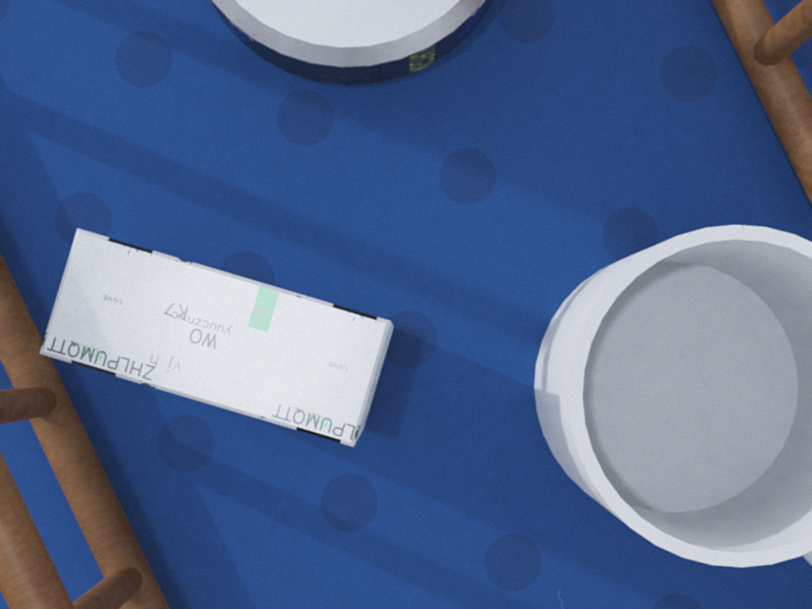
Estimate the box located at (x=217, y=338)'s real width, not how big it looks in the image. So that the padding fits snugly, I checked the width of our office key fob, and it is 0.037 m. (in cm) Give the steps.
Depth ~ 32.7 cm
Edges: (198, 400), (235, 275)
Apparent span = sqrt((235 - 198)**2 + (400 - 275)**2) = 130 px
Focal length ~ 1530 px
True span = depth * apparent span / focal length = 32.7 * 130 / 1530 = 2.8 cm
